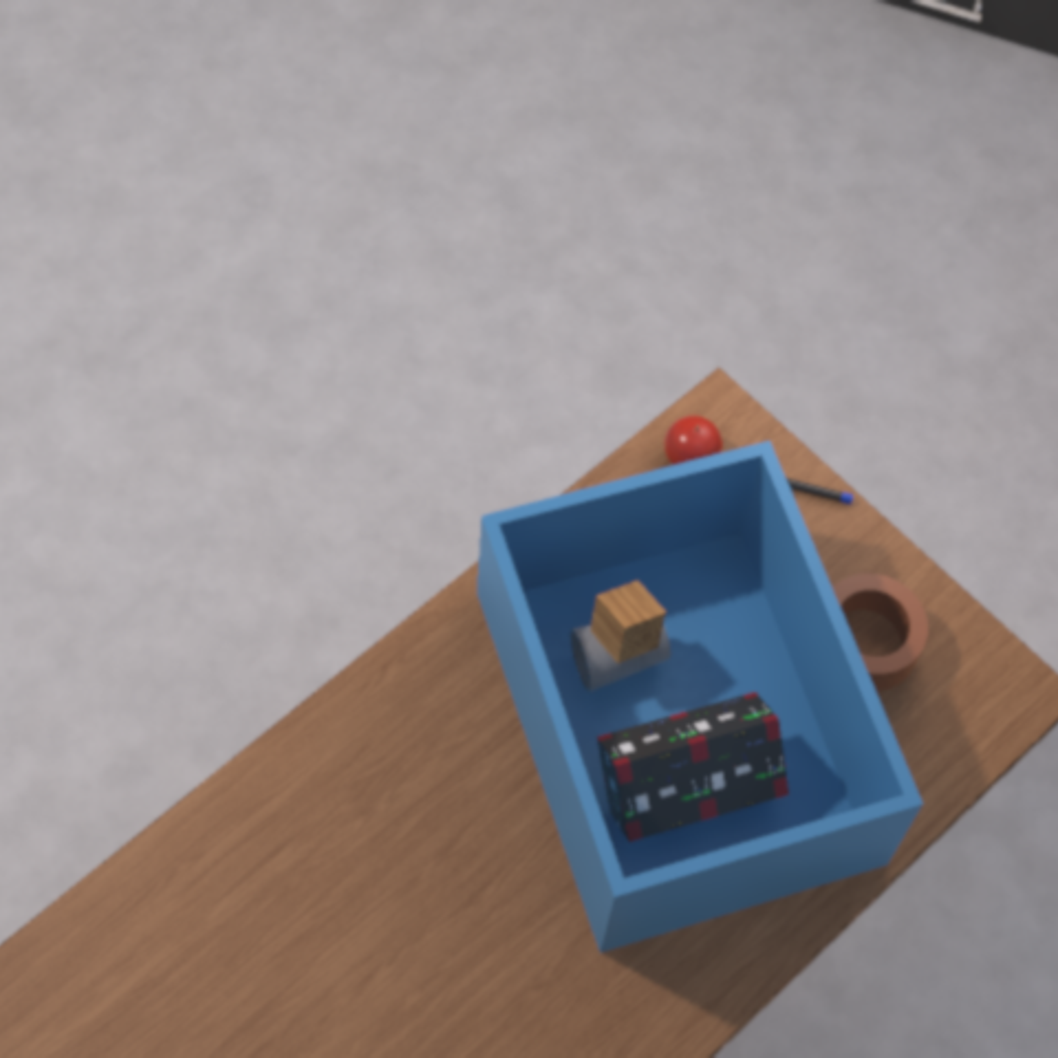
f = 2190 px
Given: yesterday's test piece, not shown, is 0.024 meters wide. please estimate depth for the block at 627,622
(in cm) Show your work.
True span ~ 7.1 cm
Opposite edges: (595, 634), (661, 608)
Apparent span = sqrt((661 - 595)**2 + (634 - 608)**2) = 71 px
Distance from the camera = focal length * true span / apparent span = 2190 * 7.1 / 71 = 219.0 cm
